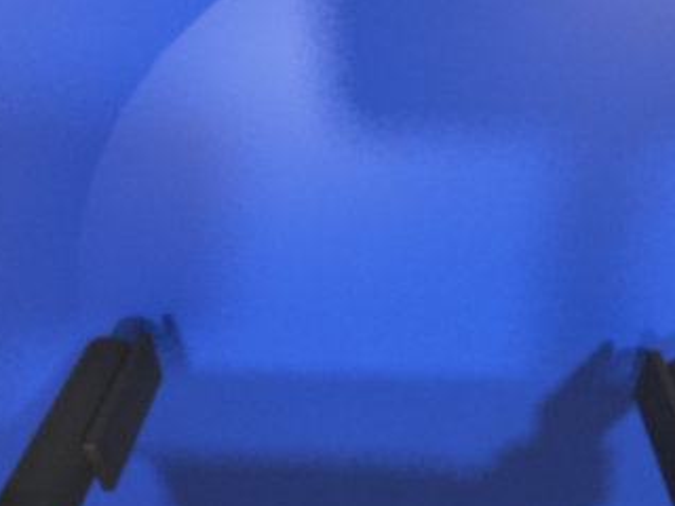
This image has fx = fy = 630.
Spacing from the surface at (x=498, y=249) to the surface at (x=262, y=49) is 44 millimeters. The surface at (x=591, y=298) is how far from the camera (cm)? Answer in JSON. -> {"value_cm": 9.4}
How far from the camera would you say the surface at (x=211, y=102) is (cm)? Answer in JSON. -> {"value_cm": 8.9}
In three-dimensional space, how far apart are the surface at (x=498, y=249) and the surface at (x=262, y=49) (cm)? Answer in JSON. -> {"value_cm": 4.4}
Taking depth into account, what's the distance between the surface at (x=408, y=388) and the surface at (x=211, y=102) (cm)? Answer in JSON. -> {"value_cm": 5.4}
